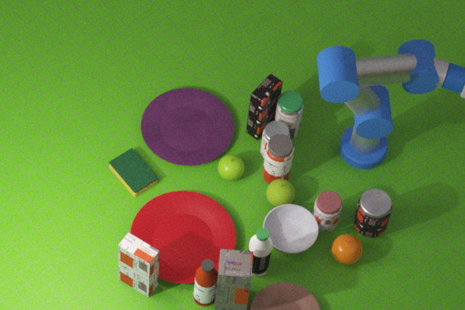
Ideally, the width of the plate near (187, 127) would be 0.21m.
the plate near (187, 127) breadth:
0.24m
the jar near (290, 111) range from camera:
3.77m
